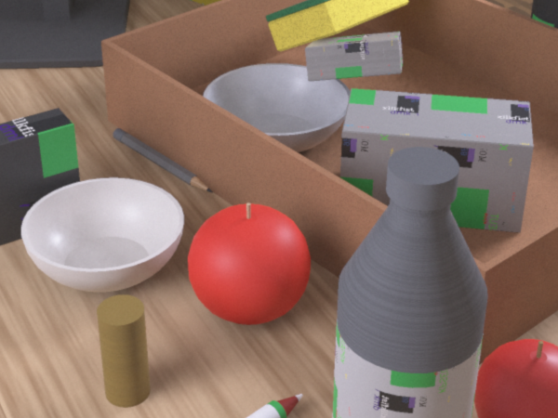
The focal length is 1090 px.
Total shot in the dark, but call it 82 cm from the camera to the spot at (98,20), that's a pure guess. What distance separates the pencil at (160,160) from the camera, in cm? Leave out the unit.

85

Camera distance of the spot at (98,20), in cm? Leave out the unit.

106

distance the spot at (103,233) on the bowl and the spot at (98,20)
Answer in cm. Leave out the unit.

35

